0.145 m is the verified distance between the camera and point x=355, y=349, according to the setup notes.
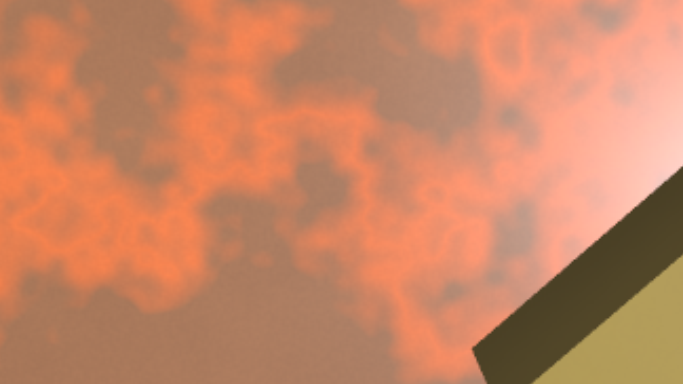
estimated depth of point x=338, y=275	0.143 m.
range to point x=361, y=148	0.14 m.
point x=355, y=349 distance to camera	0.145 m.
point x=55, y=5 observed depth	0.137 m.
